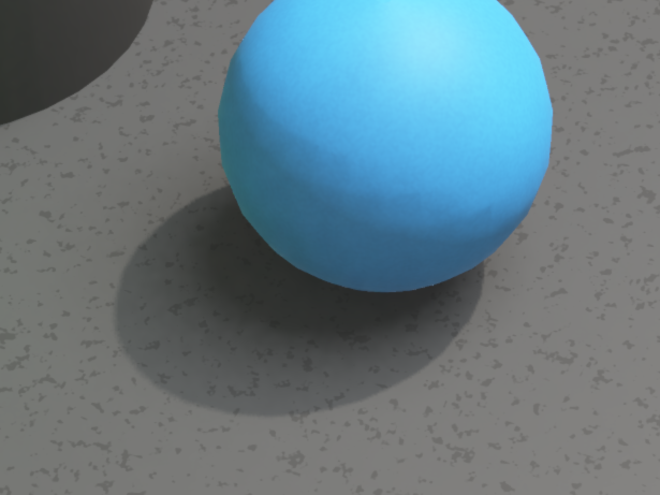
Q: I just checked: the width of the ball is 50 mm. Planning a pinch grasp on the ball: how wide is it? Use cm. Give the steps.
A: Physical size ≈ 5.0 cm (from the question)
So the width is 5.0 cm.
